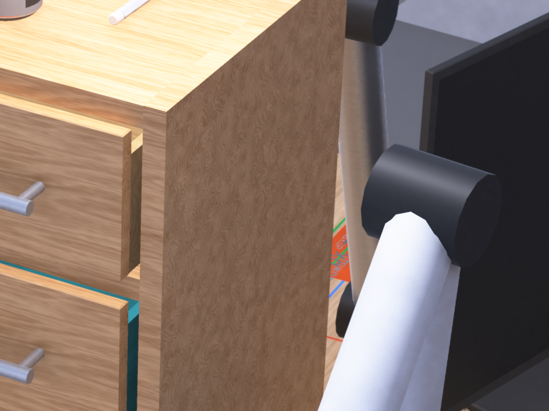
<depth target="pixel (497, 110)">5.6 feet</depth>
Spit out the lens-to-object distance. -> 5.6 feet
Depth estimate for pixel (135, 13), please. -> approximately 4.8 feet
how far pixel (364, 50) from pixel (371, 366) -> approximately 1.4 feet
